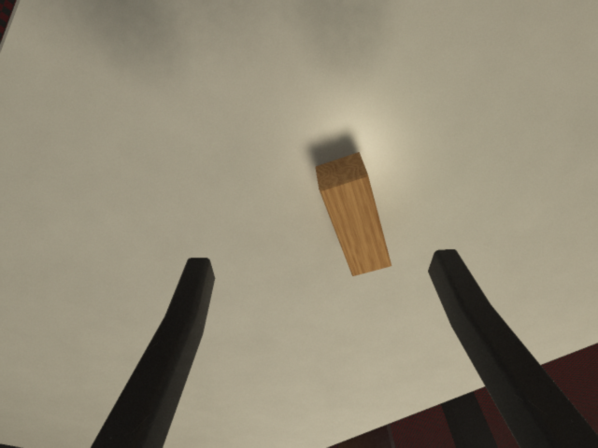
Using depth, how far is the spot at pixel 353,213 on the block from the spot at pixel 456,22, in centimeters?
11.8 cm
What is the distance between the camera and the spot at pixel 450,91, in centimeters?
20.1 cm
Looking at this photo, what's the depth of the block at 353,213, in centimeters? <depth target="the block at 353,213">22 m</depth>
It looks closer to 21.9 cm, so I'd double-check that 22 m.
